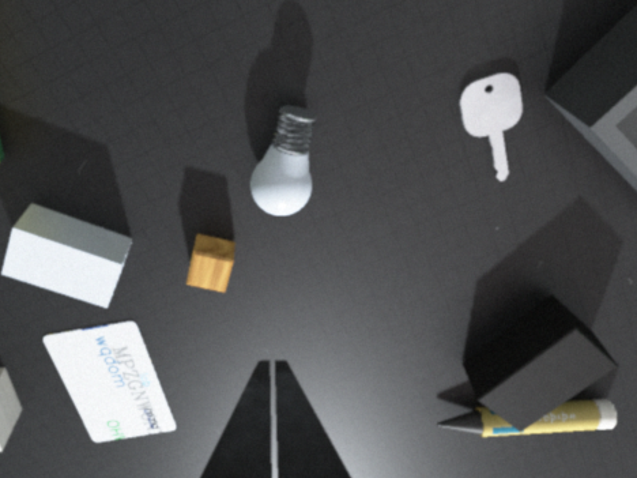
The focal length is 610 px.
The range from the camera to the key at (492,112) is 11 in.
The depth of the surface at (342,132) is 11 in.
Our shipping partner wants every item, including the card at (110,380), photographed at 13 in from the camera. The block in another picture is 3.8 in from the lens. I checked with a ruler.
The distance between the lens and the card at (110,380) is 14 in.
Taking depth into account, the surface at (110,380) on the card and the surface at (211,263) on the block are 4 in apart.
